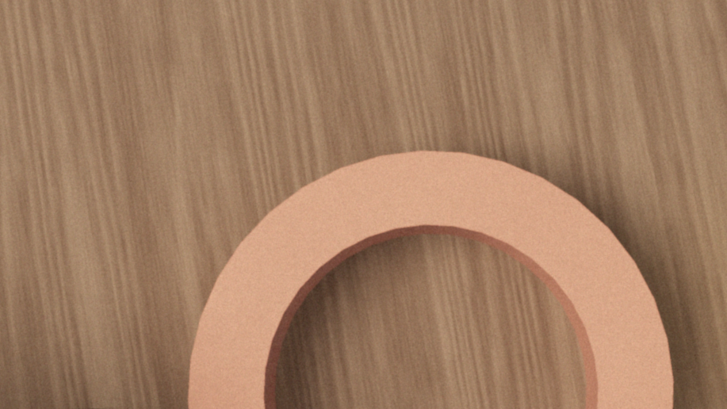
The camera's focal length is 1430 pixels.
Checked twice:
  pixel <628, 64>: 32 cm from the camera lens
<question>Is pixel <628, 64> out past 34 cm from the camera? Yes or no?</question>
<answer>No.</answer>
